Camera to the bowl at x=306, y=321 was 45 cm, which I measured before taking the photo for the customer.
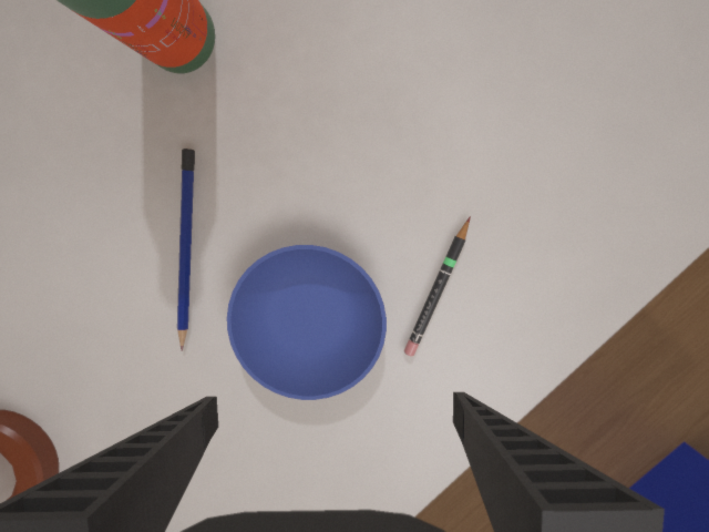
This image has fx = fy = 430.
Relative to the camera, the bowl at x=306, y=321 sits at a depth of 45 cm.
